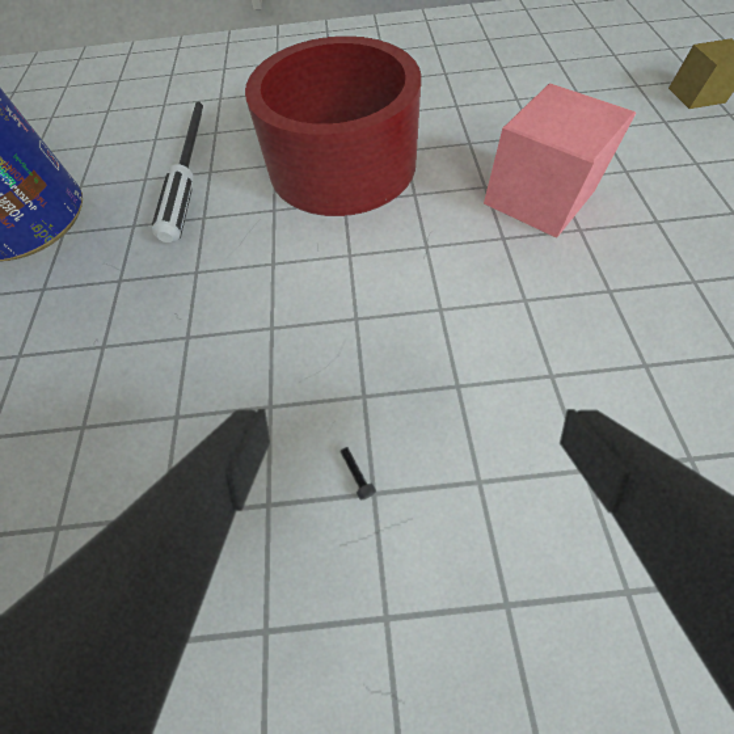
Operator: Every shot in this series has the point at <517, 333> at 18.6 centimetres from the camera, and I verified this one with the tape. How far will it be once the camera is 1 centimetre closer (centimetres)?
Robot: 17.6 centimetres
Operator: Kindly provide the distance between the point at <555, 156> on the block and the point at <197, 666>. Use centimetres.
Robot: 24.8 centimetres
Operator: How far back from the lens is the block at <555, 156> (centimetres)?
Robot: 18.1 centimetres
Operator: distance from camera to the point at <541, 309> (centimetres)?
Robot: 19.1 centimetres
